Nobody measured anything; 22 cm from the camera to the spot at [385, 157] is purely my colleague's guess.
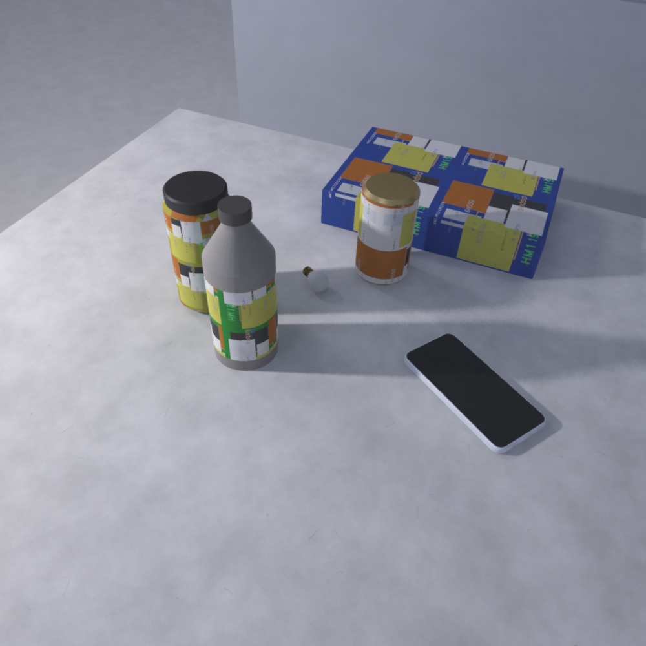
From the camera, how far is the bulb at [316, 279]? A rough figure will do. about 71 cm
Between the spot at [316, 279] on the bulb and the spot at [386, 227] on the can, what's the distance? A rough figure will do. about 10 cm
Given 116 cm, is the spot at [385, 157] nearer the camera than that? yes
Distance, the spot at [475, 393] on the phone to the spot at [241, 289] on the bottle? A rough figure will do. about 26 cm
